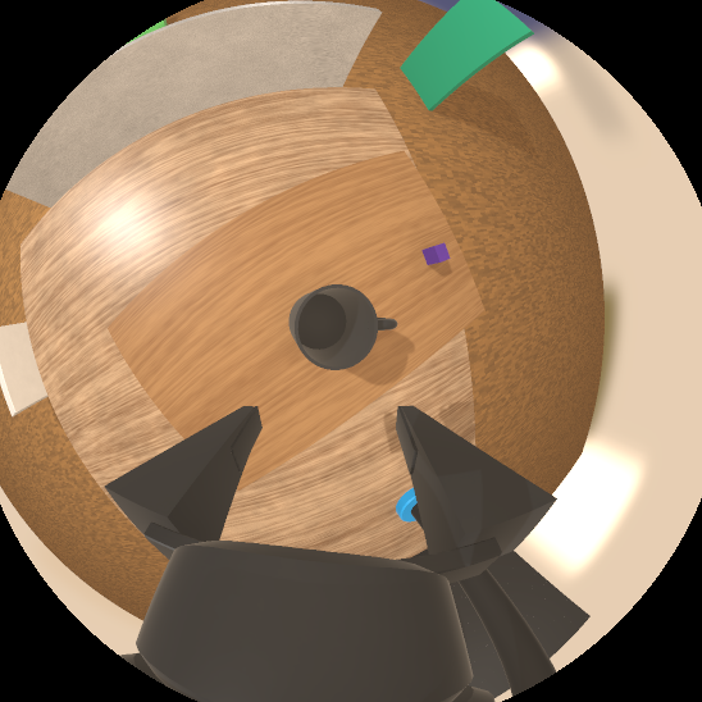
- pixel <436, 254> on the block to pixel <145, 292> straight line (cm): 37.3
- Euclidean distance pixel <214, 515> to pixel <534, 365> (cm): 214.1
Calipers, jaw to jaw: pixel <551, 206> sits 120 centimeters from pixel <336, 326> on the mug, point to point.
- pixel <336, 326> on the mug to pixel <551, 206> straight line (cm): 120
